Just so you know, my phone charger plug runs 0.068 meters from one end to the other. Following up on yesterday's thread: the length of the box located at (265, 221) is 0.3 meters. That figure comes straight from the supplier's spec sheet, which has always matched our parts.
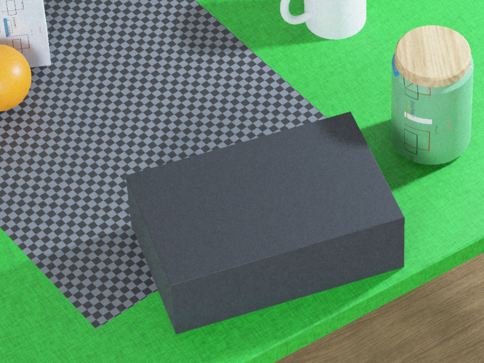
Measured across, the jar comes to 0.1 meters.
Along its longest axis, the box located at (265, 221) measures 0.3 meters.
